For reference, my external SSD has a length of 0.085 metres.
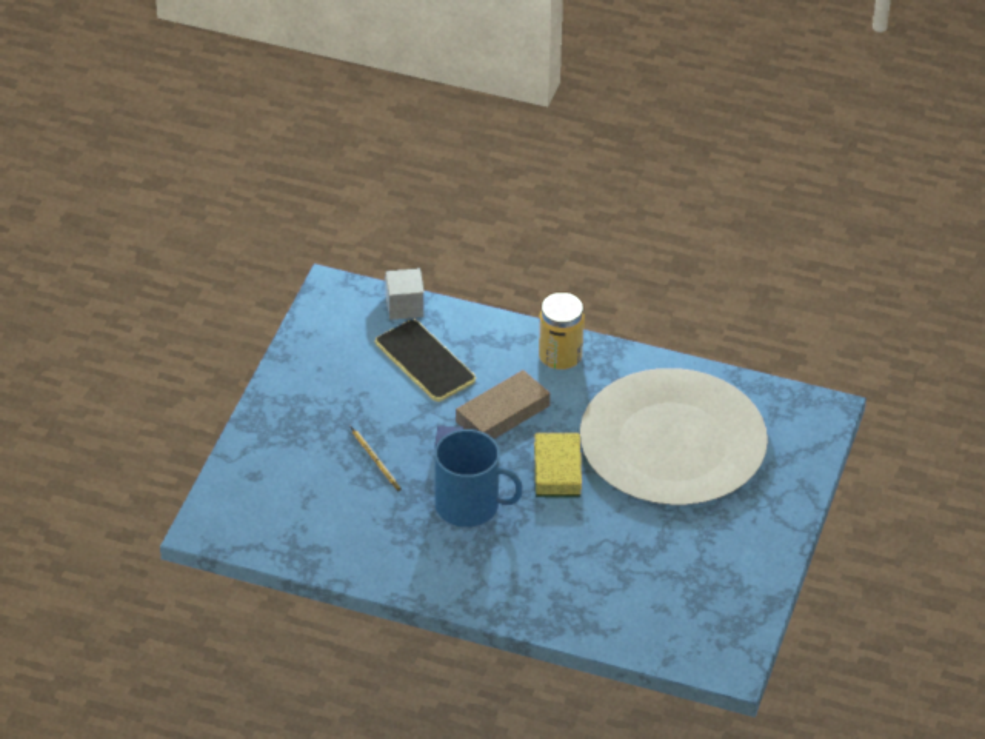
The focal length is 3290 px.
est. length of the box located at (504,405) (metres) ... 0.13
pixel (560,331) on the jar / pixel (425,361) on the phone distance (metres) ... 0.21
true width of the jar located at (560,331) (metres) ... 0.06
